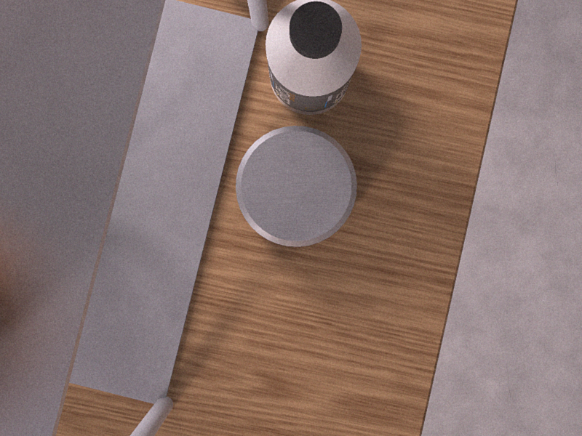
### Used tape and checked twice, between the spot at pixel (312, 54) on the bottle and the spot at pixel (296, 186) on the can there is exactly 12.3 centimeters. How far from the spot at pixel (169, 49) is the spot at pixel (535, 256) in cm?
100.5 centimeters

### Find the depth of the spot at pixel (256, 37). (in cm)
58 centimeters

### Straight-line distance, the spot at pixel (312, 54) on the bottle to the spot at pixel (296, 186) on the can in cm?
12.3 centimeters

